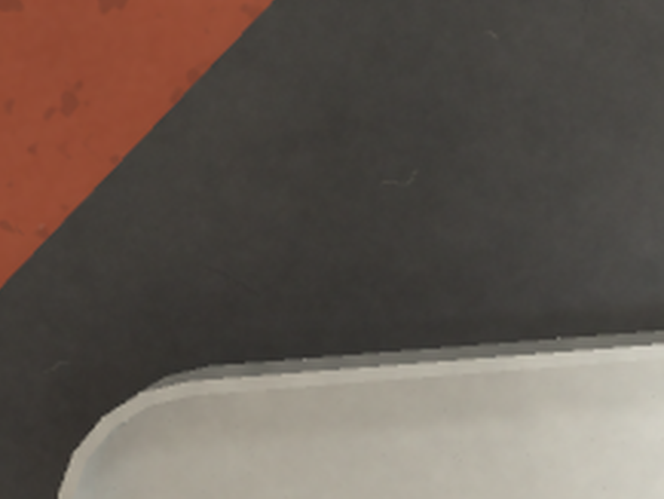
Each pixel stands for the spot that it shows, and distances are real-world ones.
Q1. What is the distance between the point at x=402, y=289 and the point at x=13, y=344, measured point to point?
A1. approximately 4 inches

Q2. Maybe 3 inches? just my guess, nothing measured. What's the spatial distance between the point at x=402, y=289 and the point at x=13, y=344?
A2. approximately 4 inches

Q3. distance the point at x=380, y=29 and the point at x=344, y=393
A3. approximately 3 inches

